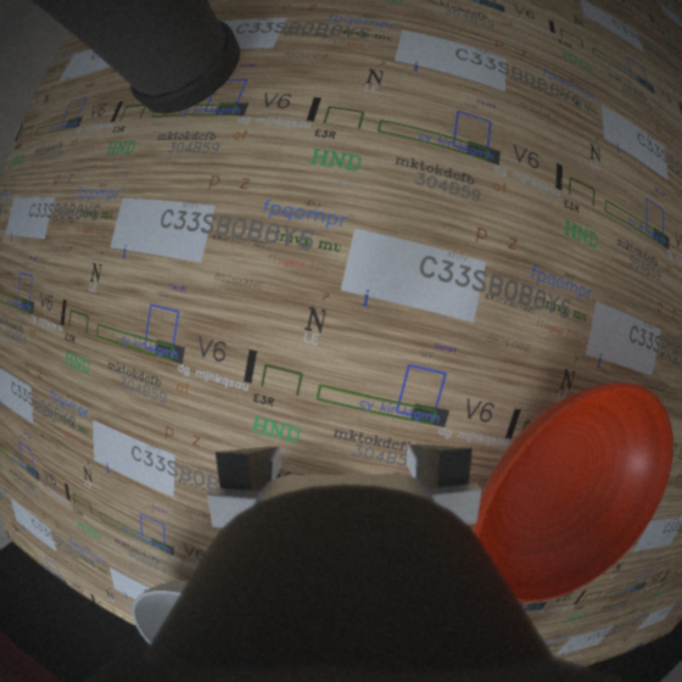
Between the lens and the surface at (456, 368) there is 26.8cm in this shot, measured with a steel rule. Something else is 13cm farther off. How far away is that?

39.8cm

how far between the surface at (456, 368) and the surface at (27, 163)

59.1cm

